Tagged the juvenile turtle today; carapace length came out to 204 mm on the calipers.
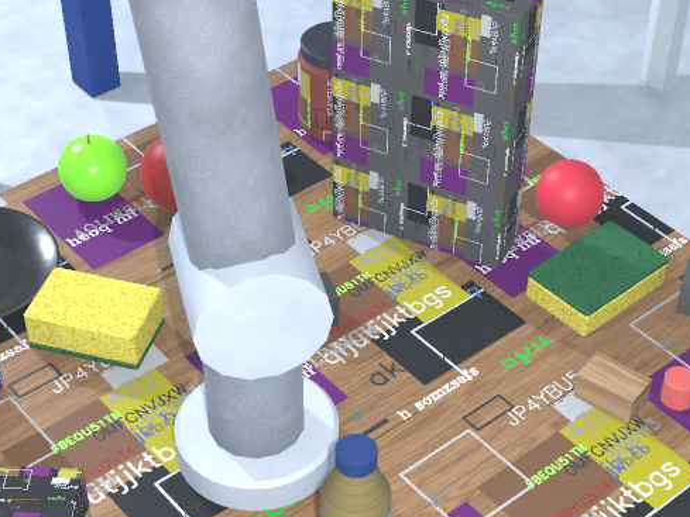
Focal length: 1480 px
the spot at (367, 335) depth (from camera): 1330 mm
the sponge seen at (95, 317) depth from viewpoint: 1288 mm
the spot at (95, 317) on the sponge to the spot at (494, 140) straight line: 382 mm
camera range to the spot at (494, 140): 1303 mm
